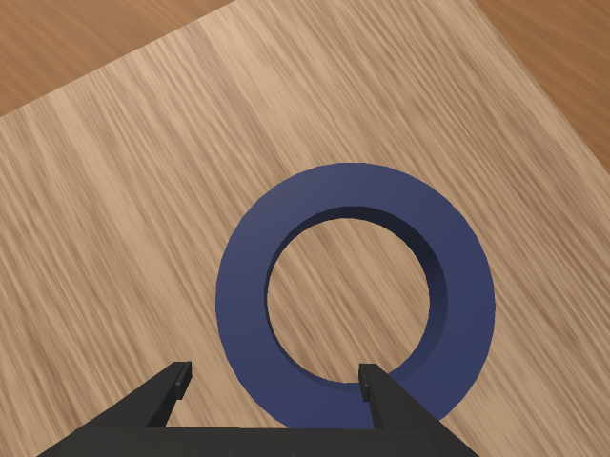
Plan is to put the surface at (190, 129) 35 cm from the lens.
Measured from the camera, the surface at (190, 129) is 21.1 cm away.
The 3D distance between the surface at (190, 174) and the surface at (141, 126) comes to 3.6 cm.
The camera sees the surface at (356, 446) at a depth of 8.6 cm.
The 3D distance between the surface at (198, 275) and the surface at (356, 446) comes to 12.8 cm.
